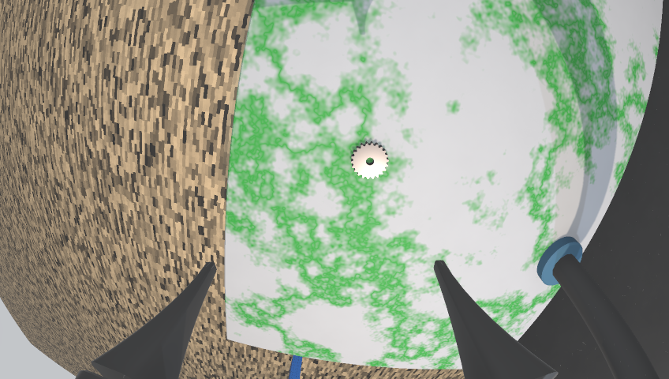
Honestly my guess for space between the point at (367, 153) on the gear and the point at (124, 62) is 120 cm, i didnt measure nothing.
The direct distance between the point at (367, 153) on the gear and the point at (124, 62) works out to 110.4 cm.
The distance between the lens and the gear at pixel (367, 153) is 30.8 cm.
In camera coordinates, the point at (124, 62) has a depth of 84.1 cm.
